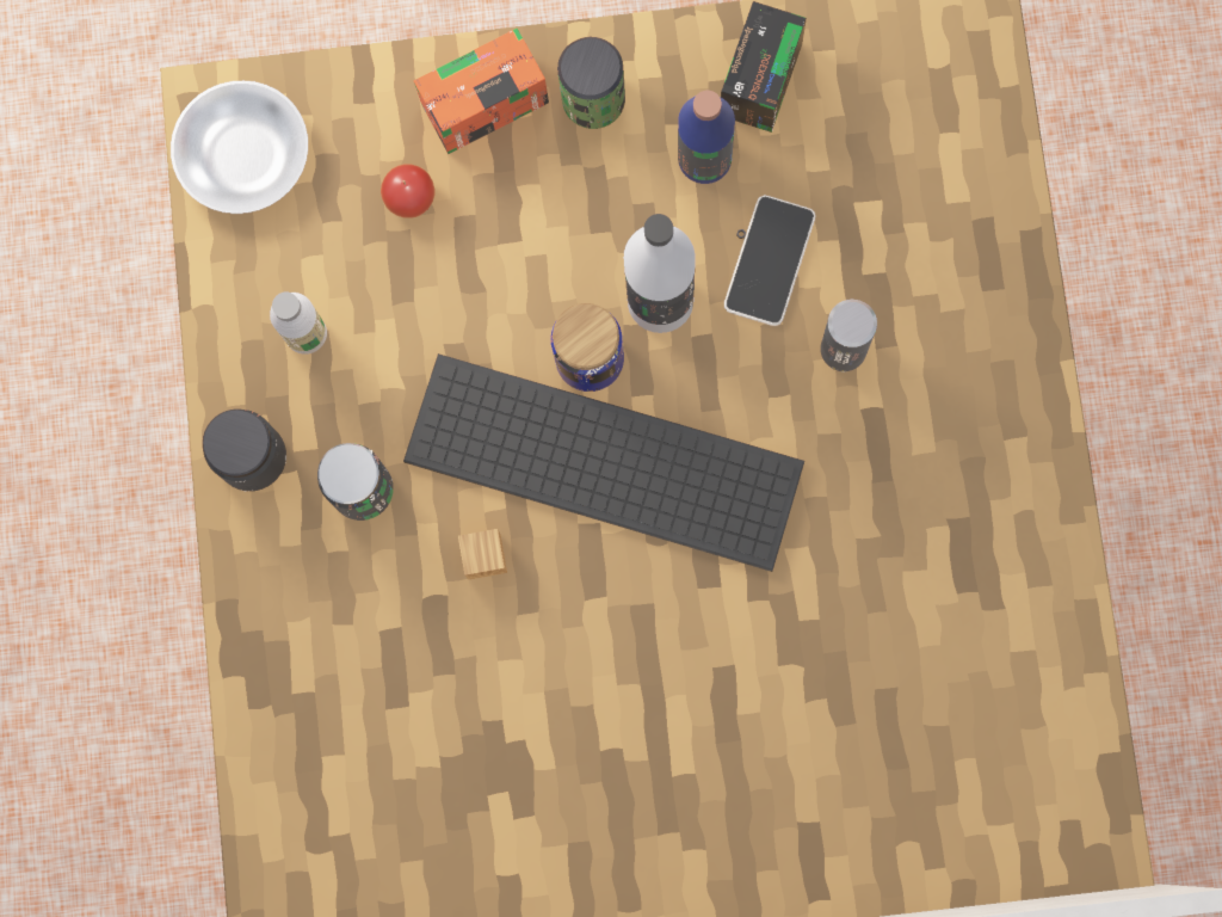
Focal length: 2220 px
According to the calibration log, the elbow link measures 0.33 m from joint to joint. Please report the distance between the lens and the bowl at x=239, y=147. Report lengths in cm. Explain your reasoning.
True size: about 15.7 cm
Opposite edges: (171, 147), (307, 147)
Size in pixels = 307 - 171 = 136 px
Depth = focal length * true size / size in pixels = 2220 * 15.7 / 136 = 256.3 cm
